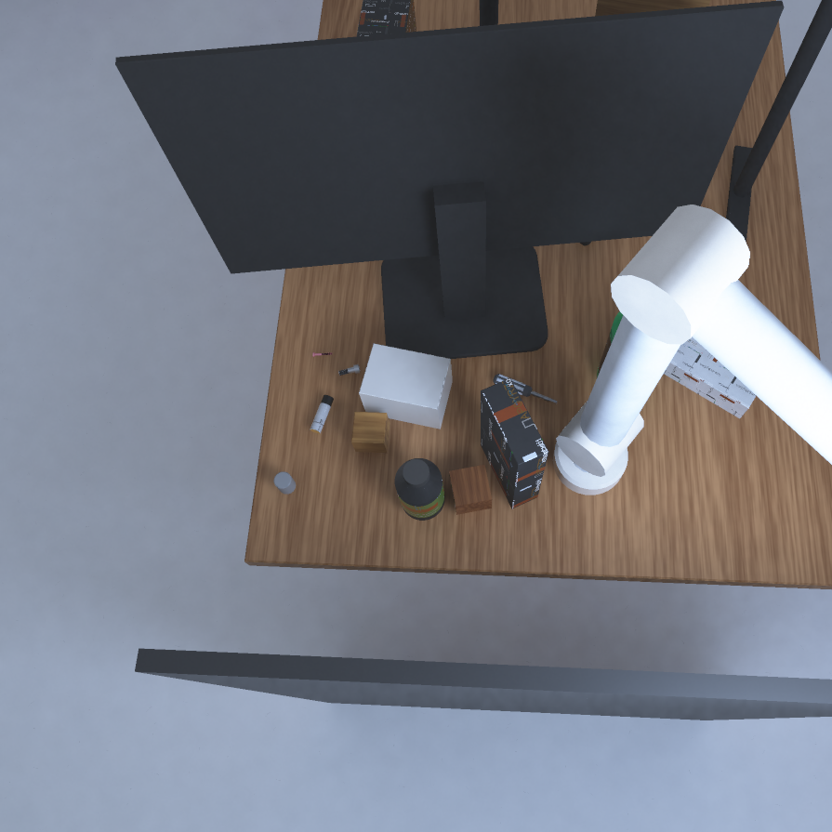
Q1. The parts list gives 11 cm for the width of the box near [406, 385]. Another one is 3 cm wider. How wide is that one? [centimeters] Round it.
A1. 14 cm

